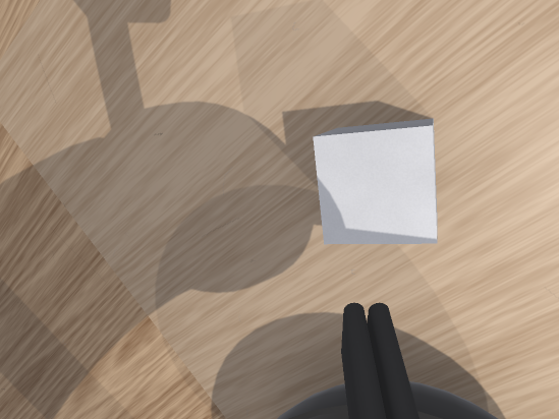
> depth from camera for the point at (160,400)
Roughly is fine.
About 31cm
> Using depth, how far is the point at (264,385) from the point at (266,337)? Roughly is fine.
About 4cm
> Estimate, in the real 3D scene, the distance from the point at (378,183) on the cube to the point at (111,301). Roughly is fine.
About 22cm
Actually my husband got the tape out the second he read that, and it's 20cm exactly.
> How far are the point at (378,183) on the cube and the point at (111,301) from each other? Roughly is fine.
20cm
